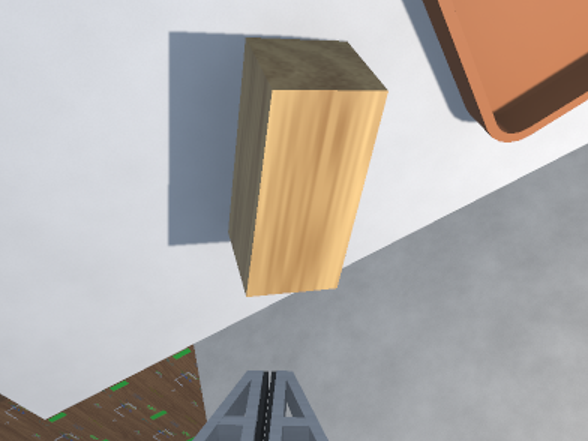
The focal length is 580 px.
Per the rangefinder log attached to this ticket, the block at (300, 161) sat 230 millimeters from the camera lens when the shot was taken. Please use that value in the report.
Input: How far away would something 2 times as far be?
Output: 460 millimeters
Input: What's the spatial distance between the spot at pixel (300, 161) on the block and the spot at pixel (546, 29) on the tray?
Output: 144 millimeters
